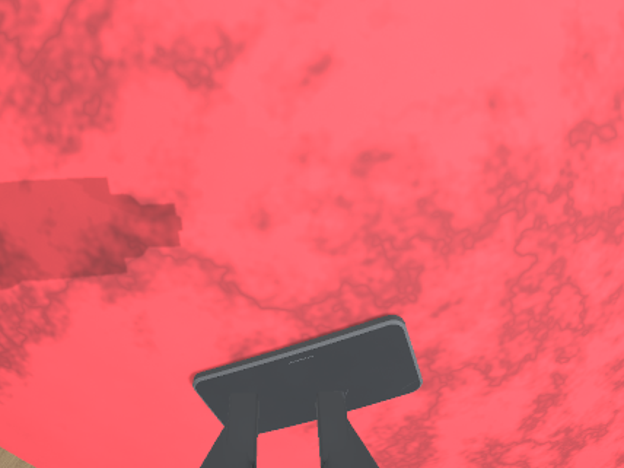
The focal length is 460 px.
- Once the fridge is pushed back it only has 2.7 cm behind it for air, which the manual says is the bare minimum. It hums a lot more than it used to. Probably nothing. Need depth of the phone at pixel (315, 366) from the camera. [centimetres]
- 27.7 cm.
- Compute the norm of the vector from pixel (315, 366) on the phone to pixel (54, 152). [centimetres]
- 19.6 cm.
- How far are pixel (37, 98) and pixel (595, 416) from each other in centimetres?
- 48.2 cm.
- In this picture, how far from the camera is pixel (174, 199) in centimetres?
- 22.7 cm.
